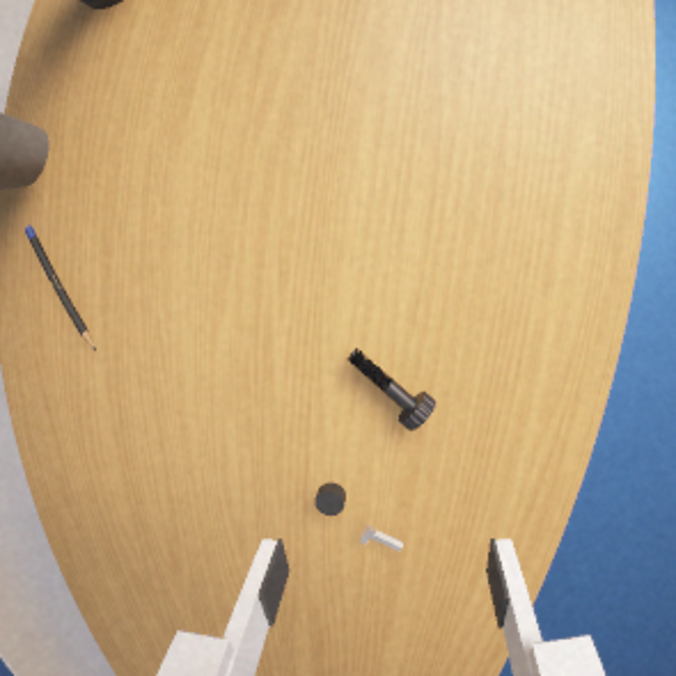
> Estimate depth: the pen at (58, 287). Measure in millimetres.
321 millimeters.
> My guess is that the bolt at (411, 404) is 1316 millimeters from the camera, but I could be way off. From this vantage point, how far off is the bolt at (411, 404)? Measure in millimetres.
285 millimeters.
